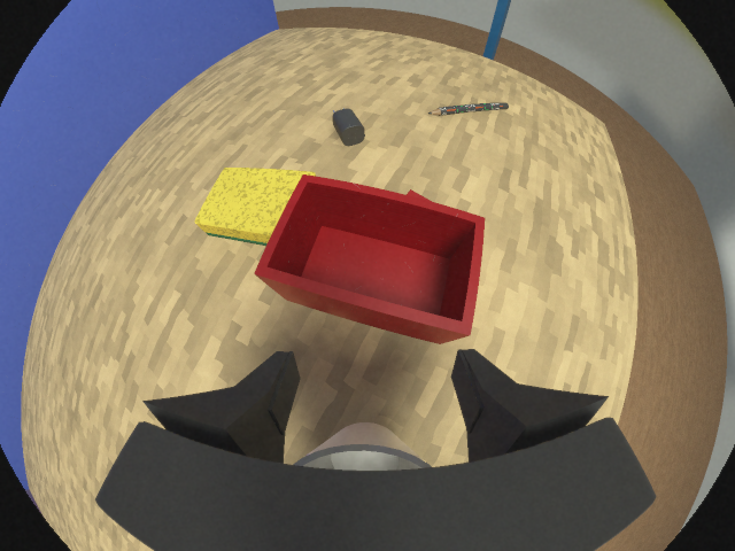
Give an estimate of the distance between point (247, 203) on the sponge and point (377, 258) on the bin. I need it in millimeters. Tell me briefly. They're about 121 mm apart.
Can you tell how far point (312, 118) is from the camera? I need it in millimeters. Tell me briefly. Around 271 mm.
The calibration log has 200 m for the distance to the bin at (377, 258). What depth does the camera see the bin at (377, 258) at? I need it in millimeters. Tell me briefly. I think there's been a mix-up: it looks like 201 mm, not 200 m.
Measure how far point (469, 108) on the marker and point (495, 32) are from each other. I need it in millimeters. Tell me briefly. Around 1131 mm, point to point.
